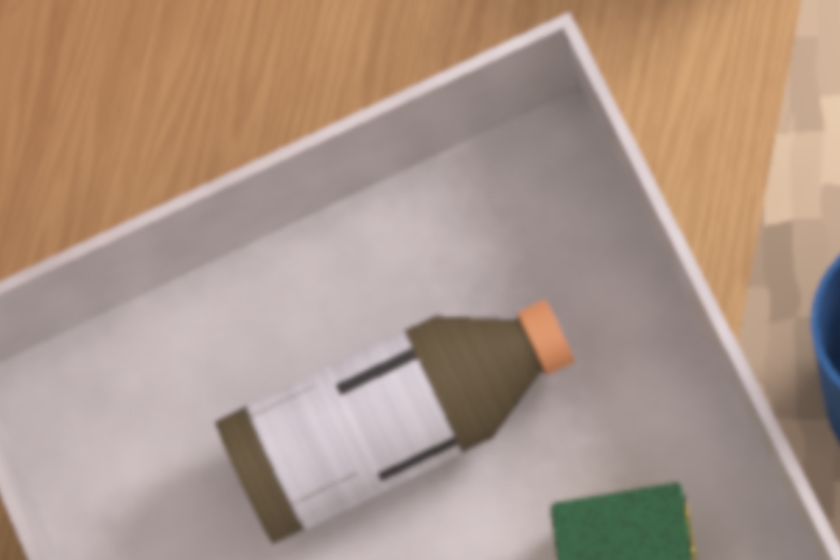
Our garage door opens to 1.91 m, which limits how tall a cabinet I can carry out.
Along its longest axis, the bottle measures 0.15 m.
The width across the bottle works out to 0.06 m.
